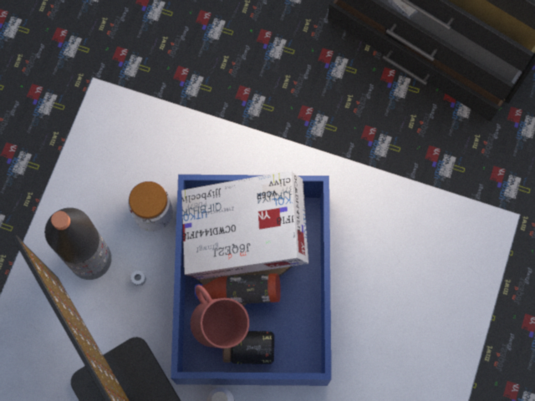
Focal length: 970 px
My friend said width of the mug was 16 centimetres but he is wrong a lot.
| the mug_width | 11 centimetres |
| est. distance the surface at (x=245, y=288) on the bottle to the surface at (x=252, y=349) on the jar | 12 centimetres |
